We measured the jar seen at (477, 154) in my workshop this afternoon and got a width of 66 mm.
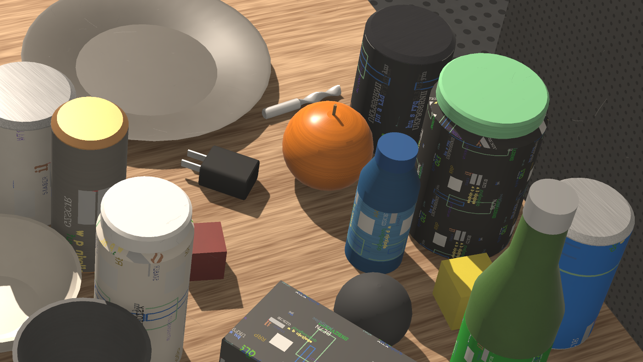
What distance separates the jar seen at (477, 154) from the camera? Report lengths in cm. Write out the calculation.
Physical span ≈ 6.6 cm (your figure)
Edge pixels: (418, 142), (532, 171)
Span in the image = √((532 - 418)² + (171 - 142)²) = 118 px
Focal length ≈ 1430 px
Depth = focal length × physical span / span in the image = 1430 × 6.6 / 118 = 80.0 cm
